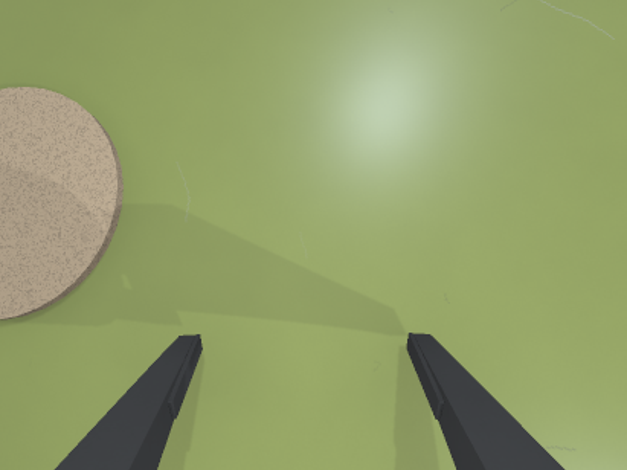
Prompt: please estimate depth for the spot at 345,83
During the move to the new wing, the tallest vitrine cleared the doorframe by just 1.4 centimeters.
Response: 14 centimeters.

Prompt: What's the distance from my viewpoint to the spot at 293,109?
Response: 13.9 centimeters.

